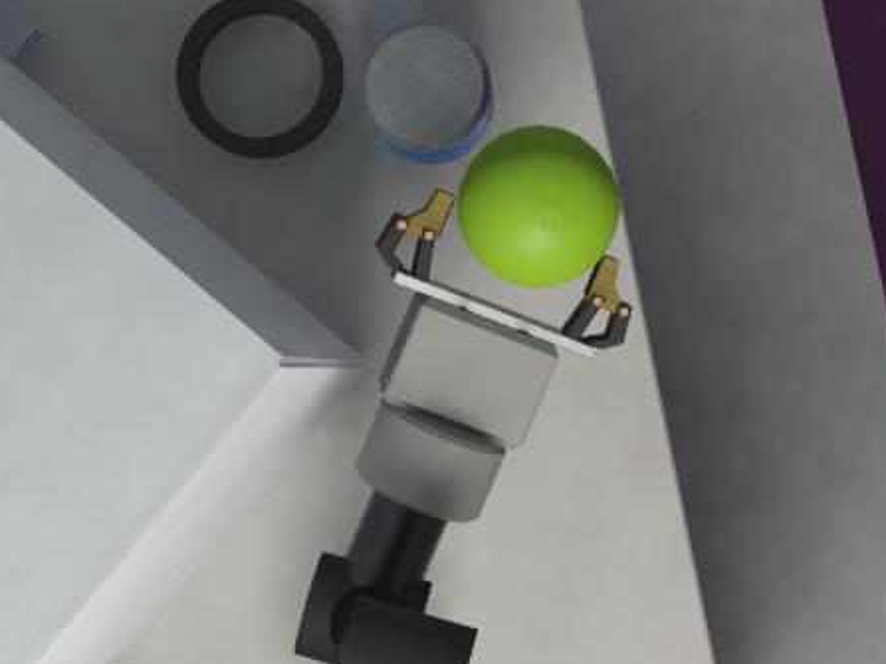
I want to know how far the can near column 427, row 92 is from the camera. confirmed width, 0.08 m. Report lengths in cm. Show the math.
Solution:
Real span = 8.0 cm (as stated)
Endpoints: (363, 105), (490, 79)
Span in the image = sqrt((490 - 363)^2 + (105 - 79)^2) = 130 px
Focal length: about 2970 px
Distance from the camera = focal length * real span / span in the image = 2970 * 8.0 / 130 = 182.8 cm
